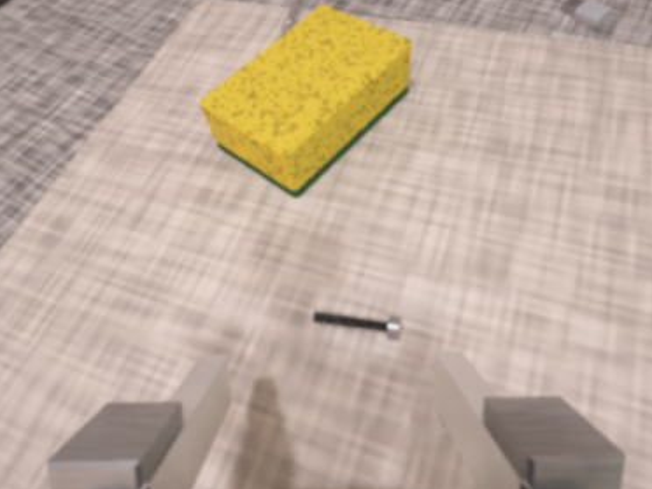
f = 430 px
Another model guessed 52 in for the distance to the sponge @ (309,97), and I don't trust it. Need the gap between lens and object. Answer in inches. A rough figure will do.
Roughly 10 in

